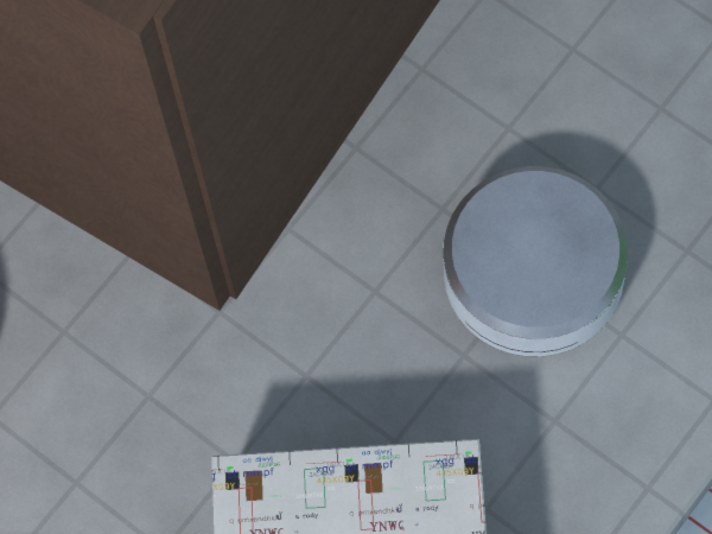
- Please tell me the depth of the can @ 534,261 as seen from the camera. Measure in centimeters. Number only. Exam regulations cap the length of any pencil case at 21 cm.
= 111.4
